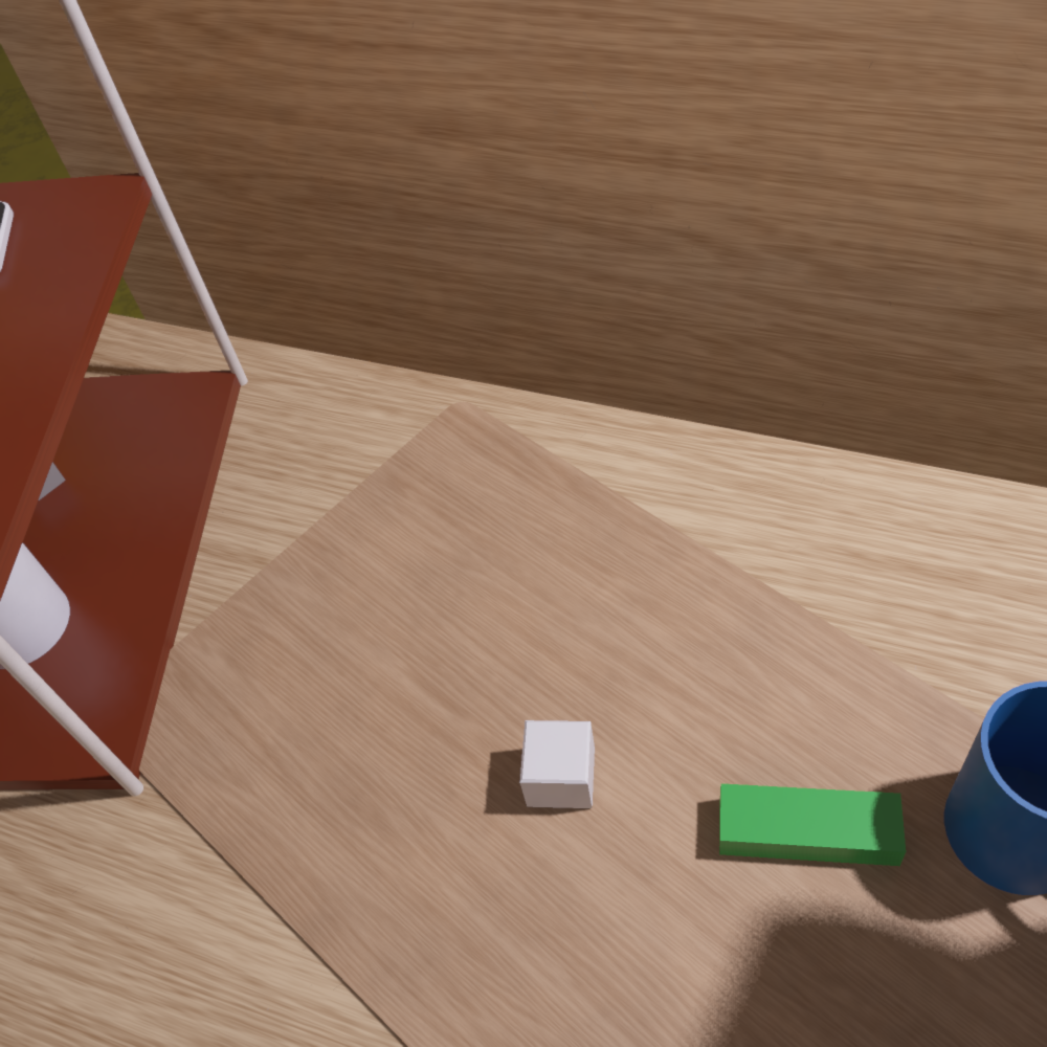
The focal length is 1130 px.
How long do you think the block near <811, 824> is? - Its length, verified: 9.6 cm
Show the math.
Real span ≈ 9.6 cm (your figure)
Answer: 9.6 cm
